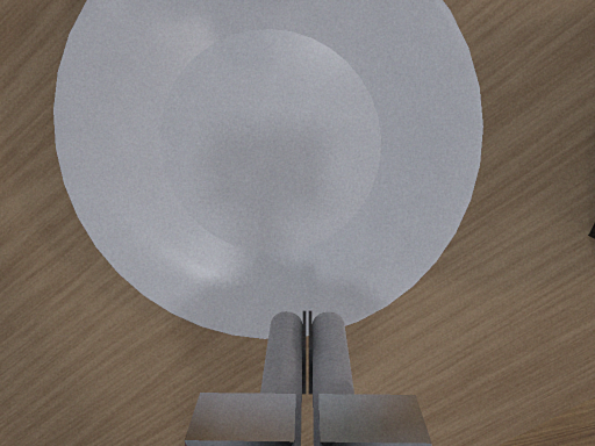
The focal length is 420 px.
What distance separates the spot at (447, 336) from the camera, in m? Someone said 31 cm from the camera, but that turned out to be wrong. 0.232
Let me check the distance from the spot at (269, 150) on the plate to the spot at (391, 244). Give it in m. 0.073
